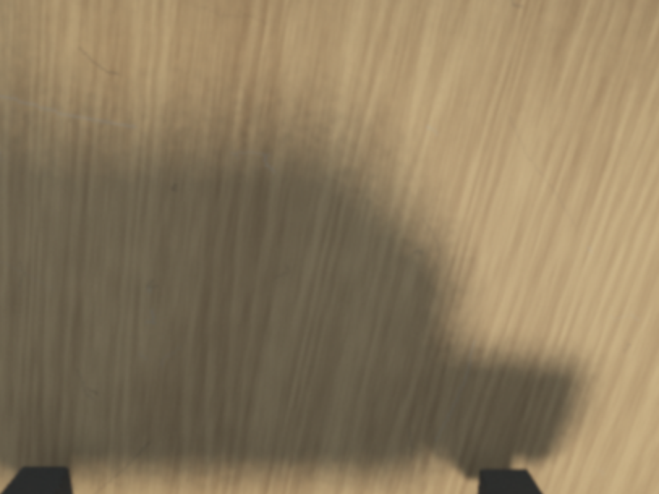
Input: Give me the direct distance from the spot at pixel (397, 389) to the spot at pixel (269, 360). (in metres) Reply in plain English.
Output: Measured in 3D, the distance from the spot at pixel (397, 389) to the spot at pixel (269, 360) is 0.027 meters.
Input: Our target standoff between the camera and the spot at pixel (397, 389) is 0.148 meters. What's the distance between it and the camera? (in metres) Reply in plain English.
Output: Relative to the camera, the spot at pixel (397, 389) sits at a depth of 0.141 meters.
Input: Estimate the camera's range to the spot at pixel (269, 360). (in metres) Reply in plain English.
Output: Along the camera's viewing axis, the spot at pixel (269, 360) is 0.138 meters out.
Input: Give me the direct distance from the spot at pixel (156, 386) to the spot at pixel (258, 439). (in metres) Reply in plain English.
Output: In the real scene, the spot at pixel (156, 386) and the spot at pixel (258, 439) are separated by 0.024 meters, point to point.
